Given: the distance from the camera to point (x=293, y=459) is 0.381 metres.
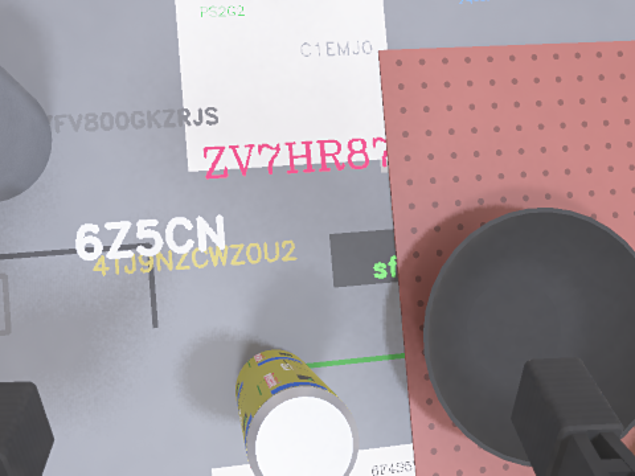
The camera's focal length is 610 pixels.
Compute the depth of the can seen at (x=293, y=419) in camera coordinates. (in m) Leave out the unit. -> 0.382
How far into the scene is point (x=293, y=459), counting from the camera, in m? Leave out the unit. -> 0.381
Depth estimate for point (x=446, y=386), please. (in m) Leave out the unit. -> 0.55
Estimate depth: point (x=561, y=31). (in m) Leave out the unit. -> 0.633
